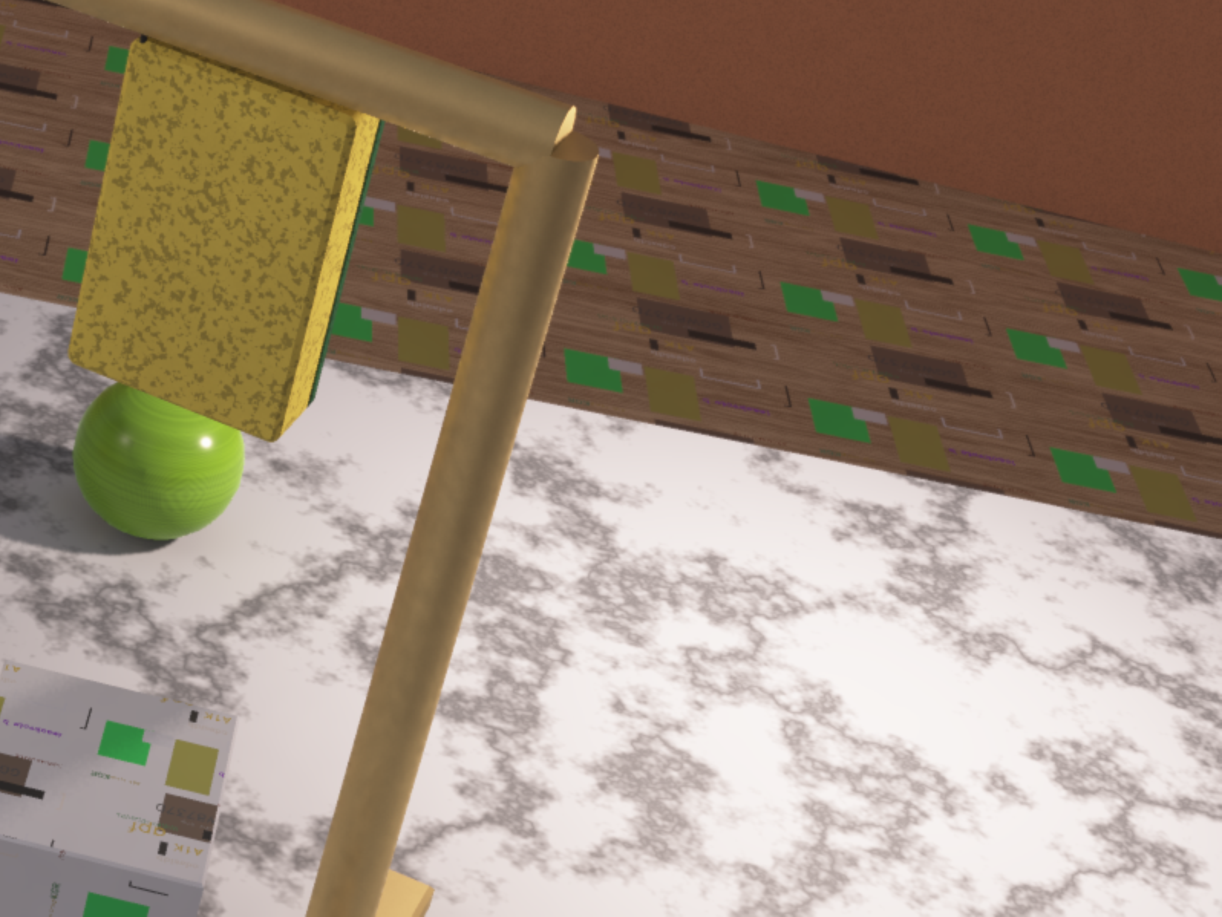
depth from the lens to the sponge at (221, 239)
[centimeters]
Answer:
87.8 cm
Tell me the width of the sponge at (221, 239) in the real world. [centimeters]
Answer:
7.5 cm
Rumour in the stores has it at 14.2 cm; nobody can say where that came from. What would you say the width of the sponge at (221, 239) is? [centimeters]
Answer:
7.5 cm
